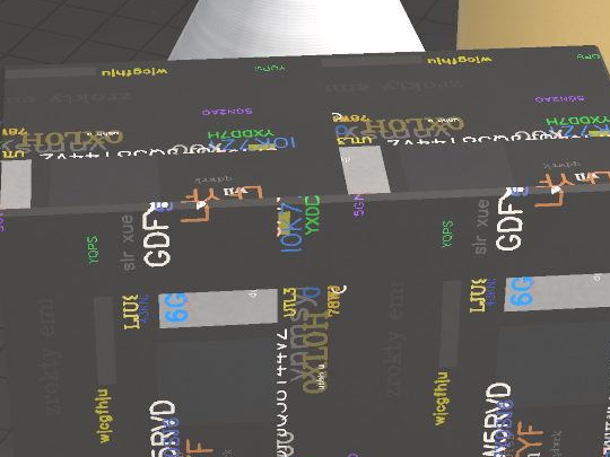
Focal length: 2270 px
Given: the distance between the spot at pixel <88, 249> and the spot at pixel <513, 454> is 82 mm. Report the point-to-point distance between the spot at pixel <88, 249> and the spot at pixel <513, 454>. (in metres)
0.082 m.
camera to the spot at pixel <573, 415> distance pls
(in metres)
0.377 m.
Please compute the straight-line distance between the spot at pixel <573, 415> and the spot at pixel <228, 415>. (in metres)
0.057 m.
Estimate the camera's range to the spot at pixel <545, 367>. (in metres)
0.371 m.
